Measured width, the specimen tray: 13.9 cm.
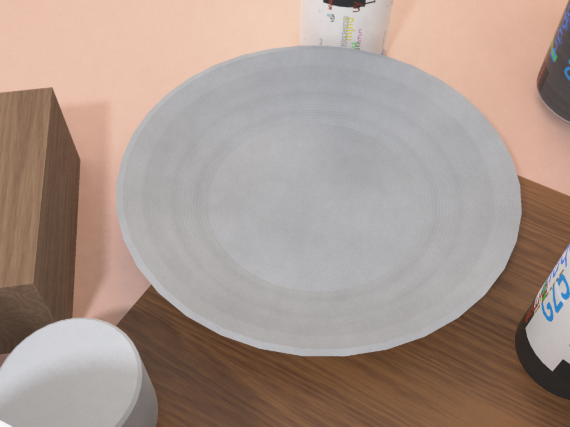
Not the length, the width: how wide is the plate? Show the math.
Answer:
Distance from the camera ≈ 28.1 cm
Edge pixels: (116, 200), (520, 200)
Apparent size = 520 - 116 = 404 px
Focal length ≈ 620 px
Real size = distance from the camera * apparent size / focal length = 28.1 * 404 / 620 = 18.3 cm
